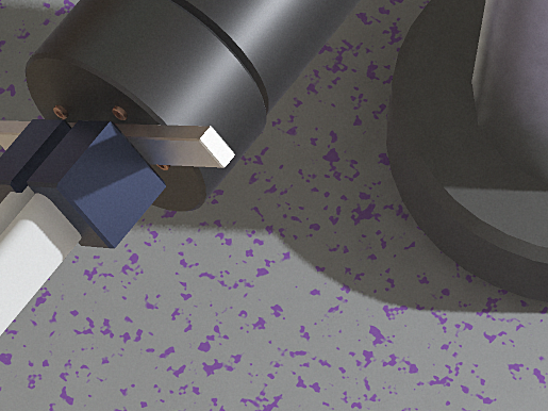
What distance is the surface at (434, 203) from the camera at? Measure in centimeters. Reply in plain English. The camera depth at the surface at (434, 203) is 115.6 cm.
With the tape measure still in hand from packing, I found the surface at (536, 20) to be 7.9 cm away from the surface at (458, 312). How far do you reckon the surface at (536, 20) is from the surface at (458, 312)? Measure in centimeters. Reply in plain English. In the real scene, the surface at (536, 20) and the surface at (458, 312) are separated by 7.9 cm, point to point.
